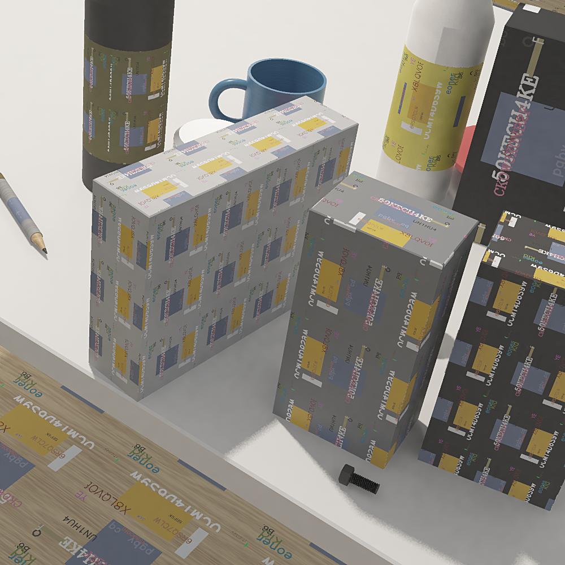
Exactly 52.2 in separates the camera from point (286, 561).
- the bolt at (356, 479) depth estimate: 20.7 in.
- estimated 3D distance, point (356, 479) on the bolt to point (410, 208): 5.9 in.
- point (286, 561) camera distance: 52.2 in.
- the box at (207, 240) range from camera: 20.8 in.
